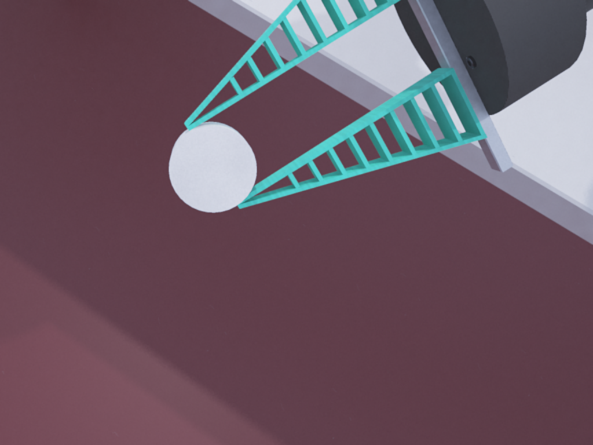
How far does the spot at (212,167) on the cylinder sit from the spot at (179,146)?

About 1.4 cm

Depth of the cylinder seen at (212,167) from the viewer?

About 22.8 cm

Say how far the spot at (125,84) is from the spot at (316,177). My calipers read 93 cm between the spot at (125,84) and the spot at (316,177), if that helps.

93 cm

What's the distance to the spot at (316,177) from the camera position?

About 23.1 cm

